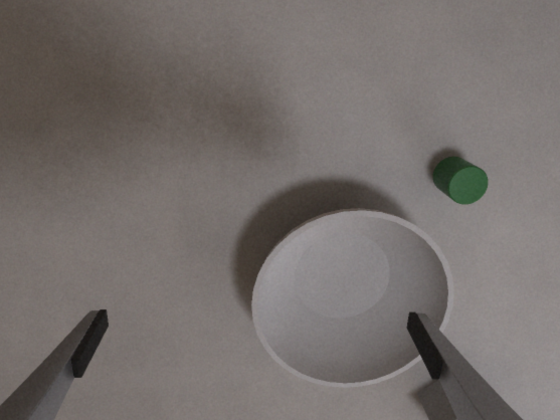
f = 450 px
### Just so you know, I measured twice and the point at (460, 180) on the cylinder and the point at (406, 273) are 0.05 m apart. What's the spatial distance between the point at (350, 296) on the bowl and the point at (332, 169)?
The point at (350, 296) on the bowl and the point at (332, 169) are 0.063 m apart.

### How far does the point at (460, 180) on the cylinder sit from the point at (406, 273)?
The straight-line distance between the point at (460, 180) on the cylinder and the point at (406, 273) is 0.05 m.

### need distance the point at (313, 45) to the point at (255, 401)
The Euclidean distance from the point at (313, 45) to the point at (255, 401) measures 0.178 m.

